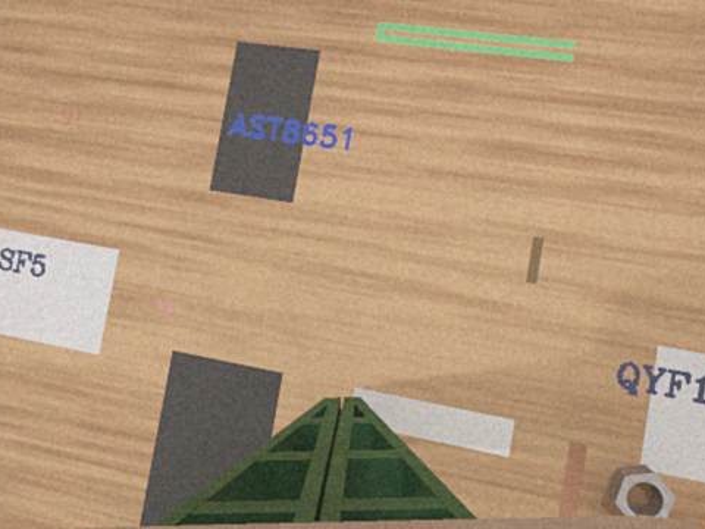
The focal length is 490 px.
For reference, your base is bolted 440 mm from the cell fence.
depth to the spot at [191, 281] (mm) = 156
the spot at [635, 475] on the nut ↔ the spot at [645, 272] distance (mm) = 53
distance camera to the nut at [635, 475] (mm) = 122
